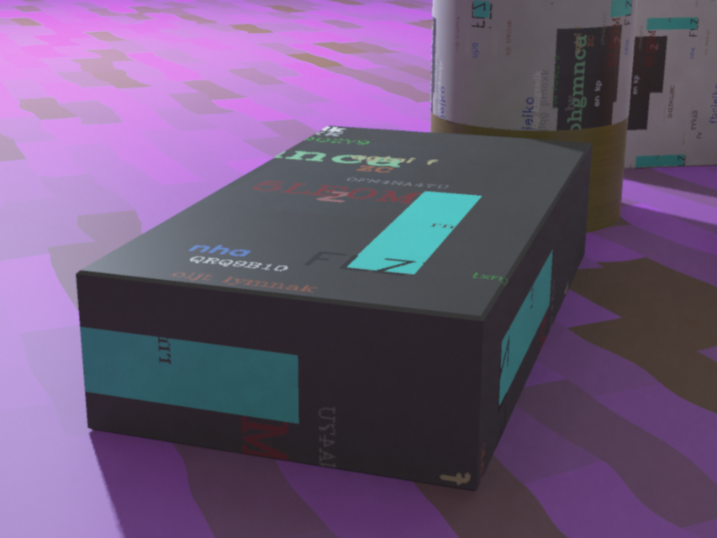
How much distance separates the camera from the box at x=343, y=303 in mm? I'd say 249 mm.
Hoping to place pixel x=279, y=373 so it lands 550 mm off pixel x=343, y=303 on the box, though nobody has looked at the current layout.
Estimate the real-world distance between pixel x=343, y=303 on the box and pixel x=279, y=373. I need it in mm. They're about 23 mm apart.
